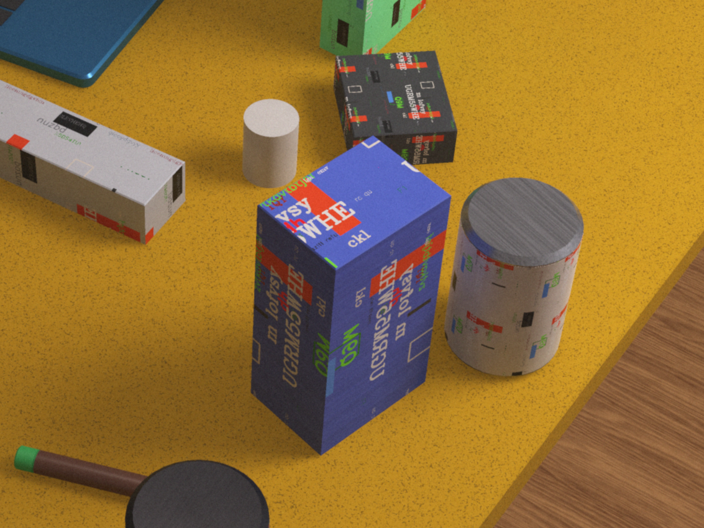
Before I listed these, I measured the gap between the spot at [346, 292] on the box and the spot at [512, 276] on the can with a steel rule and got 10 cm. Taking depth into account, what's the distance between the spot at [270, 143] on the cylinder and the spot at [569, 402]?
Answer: 21 cm
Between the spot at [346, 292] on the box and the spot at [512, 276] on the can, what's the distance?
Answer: 10 cm
